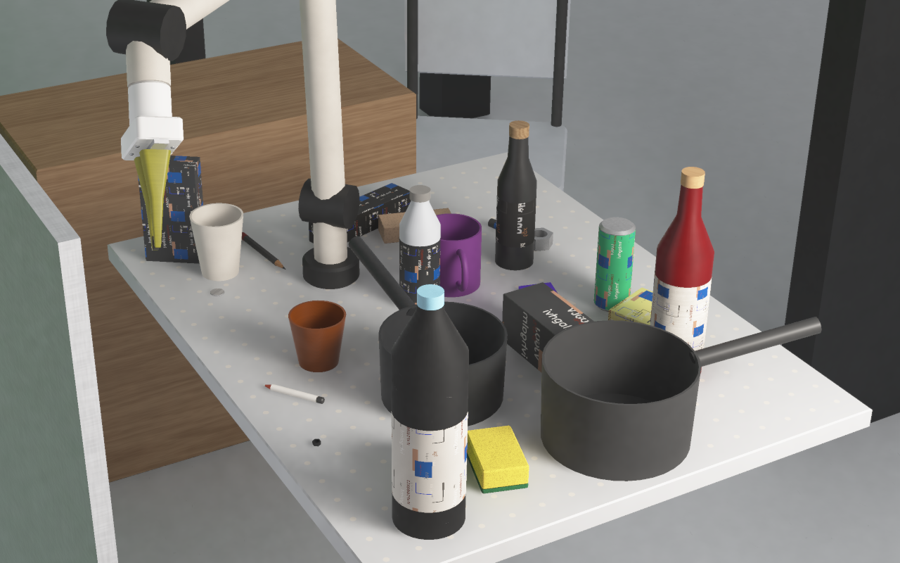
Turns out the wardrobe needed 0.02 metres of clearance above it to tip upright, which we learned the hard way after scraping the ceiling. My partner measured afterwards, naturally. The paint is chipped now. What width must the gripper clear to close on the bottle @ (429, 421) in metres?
0.09 metres
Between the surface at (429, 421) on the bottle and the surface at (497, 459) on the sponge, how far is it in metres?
0.19 metres
